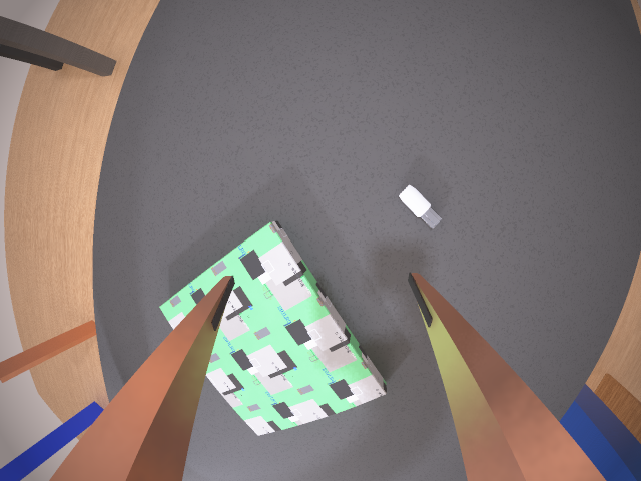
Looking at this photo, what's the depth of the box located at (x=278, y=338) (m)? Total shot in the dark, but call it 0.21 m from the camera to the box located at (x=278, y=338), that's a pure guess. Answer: About 0.242 m
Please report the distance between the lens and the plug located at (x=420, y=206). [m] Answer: About 0.212 m
